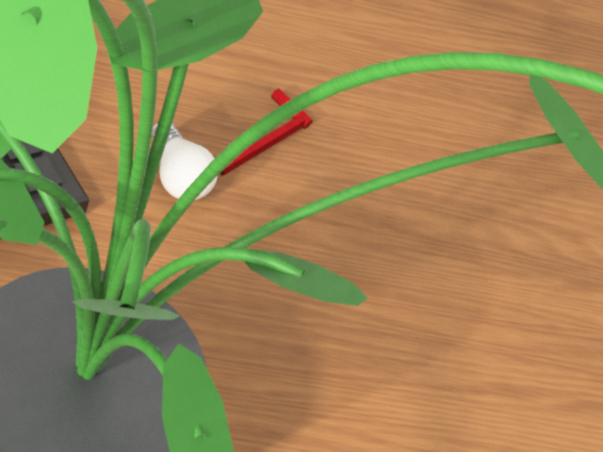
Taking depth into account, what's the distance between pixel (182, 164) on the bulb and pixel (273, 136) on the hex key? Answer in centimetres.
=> Approximately 6.7 centimetres.
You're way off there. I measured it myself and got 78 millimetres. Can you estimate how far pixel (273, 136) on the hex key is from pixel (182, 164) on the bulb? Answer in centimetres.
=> 7.8 centimetres.
